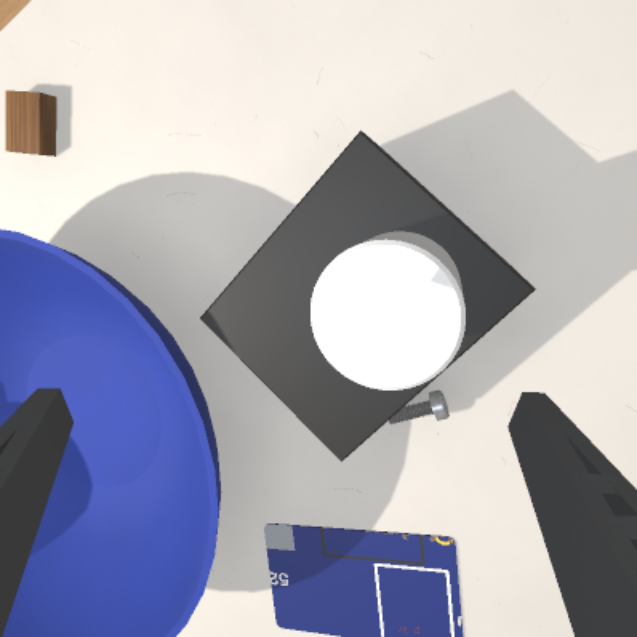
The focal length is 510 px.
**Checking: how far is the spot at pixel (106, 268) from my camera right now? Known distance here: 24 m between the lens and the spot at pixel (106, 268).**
It looks closer to 24 centimetres, so I'd double-check that 24 m.

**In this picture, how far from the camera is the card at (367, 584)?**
24.1 centimetres

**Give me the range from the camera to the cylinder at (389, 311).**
12.4 centimetres

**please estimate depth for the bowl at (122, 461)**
25.7 centimetres

